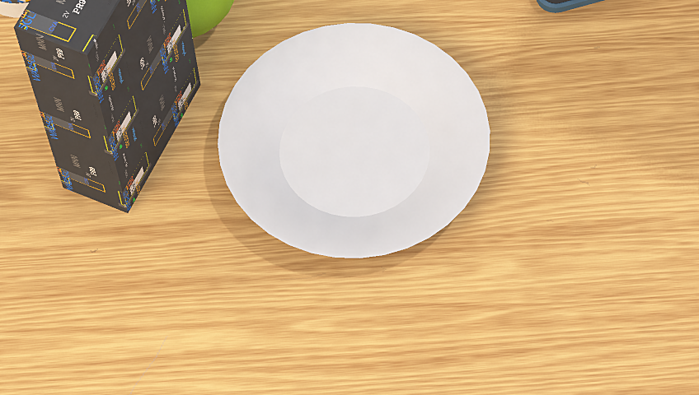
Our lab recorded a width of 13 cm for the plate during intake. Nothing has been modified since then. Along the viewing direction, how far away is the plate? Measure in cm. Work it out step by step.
Real size: about 13.0 cm (as stated)
Edge pixels: (218, 140), (489, 140)
Size in pixels = 489 - 218 = 271 px
Focal length: about 2110 px
Depth = focal length * real size / size in pixels = 2110 * 13.0 / 271 = 101.2 cm
